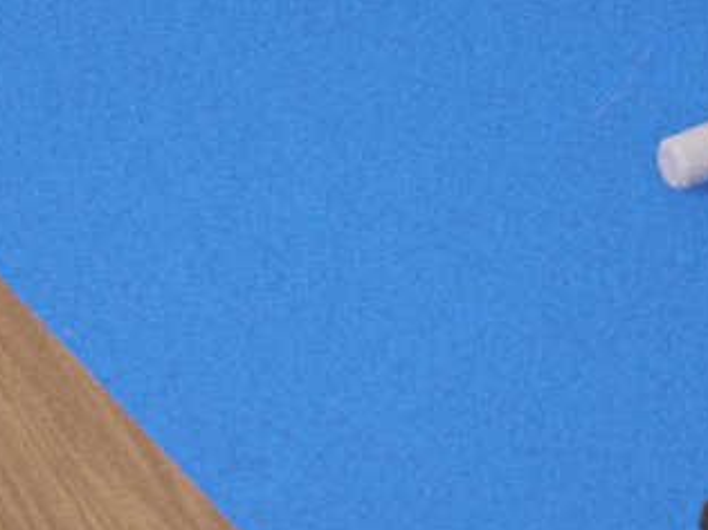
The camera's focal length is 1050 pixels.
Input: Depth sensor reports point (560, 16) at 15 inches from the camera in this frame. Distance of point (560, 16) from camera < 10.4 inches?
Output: no
